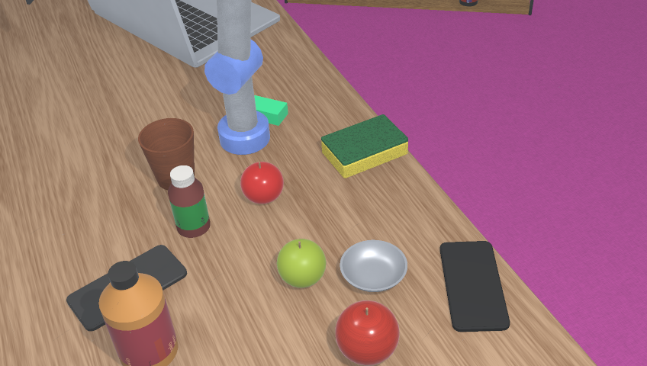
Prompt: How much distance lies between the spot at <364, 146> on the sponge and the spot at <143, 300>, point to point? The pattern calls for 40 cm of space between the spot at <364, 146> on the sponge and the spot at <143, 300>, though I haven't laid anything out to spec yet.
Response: Roughly 43.4 cm.

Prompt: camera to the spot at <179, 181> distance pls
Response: Roughly 97 cm.

